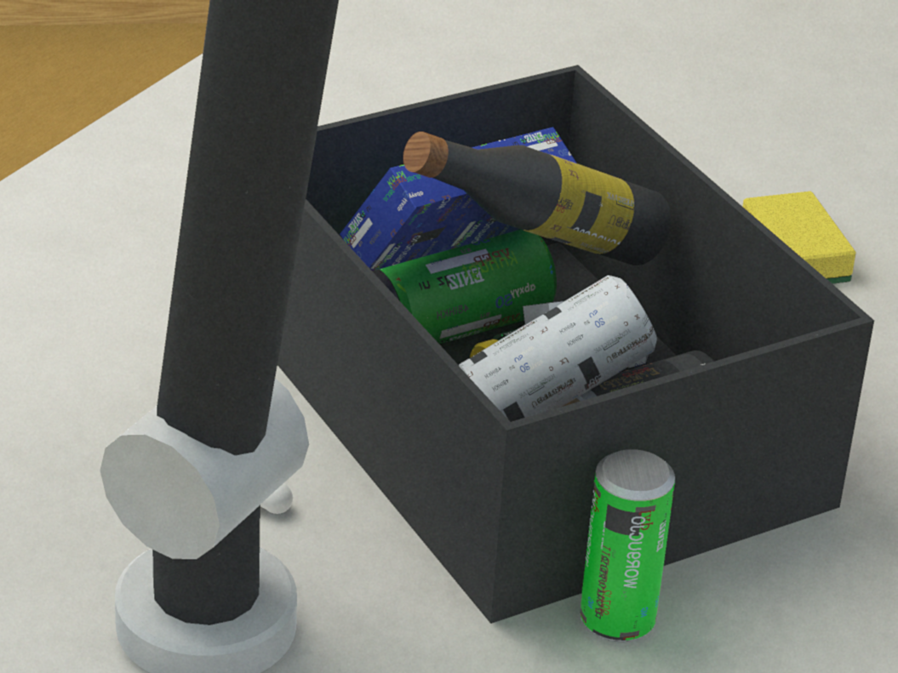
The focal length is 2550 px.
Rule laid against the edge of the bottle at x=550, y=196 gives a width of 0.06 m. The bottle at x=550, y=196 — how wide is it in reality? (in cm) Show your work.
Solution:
Actual span ≈ 6.0 cm, as given
No estimate is needed, so the answer is 6.0 cm.
